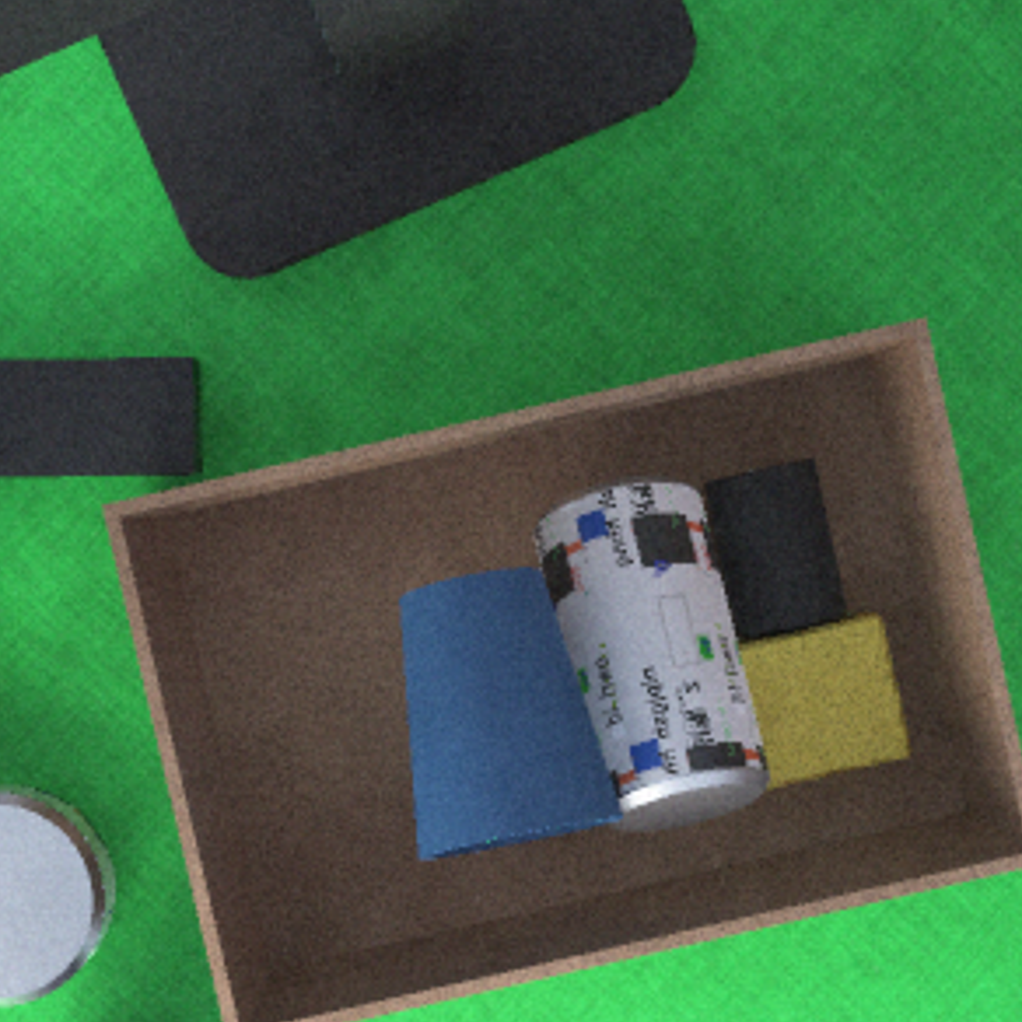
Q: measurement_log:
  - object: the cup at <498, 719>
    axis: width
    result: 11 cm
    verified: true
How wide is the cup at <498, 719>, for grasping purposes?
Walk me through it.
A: True size = 11.0 cm (given)
Answer: 11.0 cm
